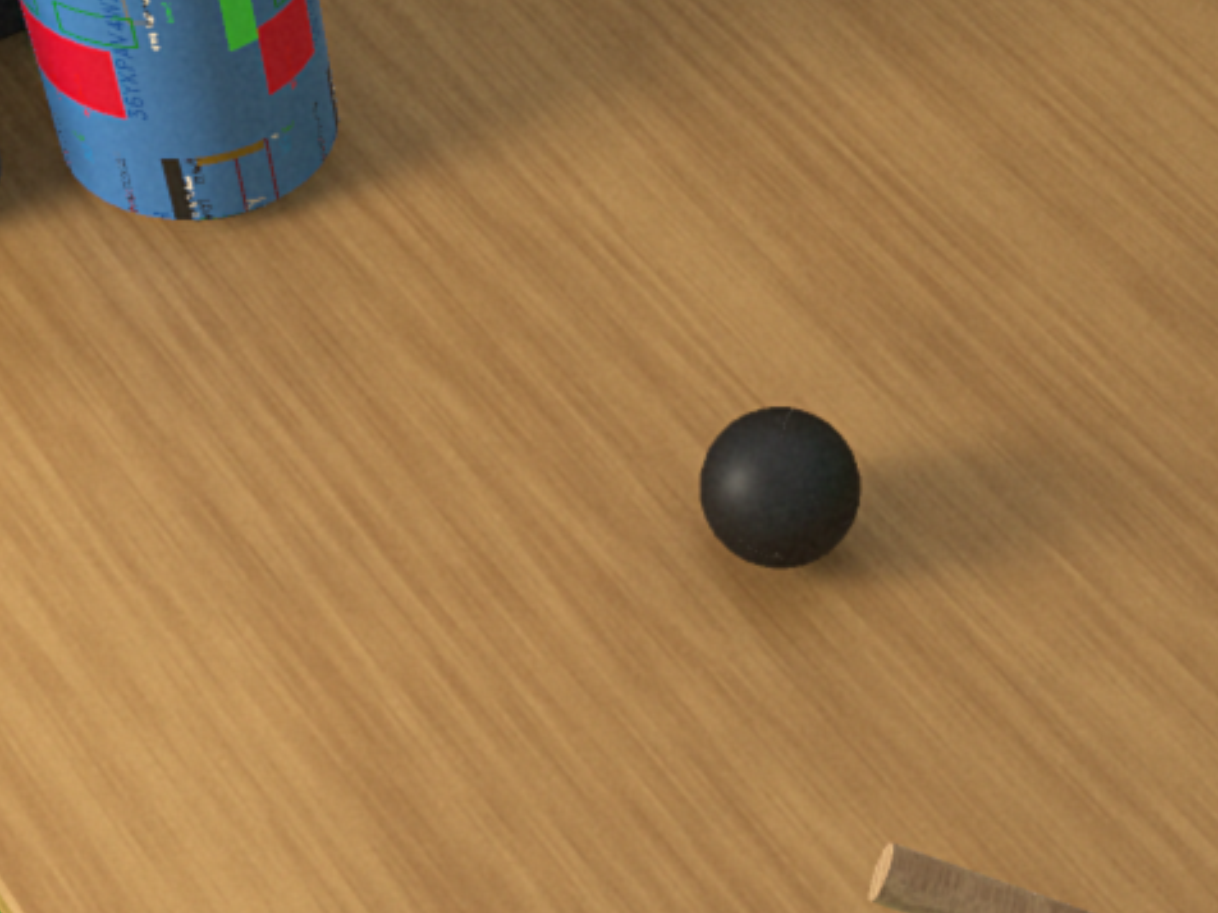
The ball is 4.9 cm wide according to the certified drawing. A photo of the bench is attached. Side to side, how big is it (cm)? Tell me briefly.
Edge to edge, the ball spans 4.9 cm.
